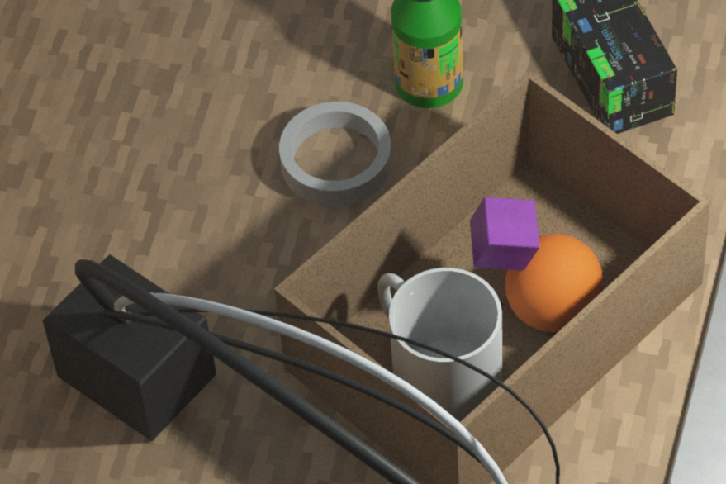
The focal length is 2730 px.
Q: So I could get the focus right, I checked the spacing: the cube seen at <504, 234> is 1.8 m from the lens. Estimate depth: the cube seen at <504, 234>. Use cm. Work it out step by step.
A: Distance: about 180.0 cm, as given
No estimate is needed, so the answer is 180.0 cm.
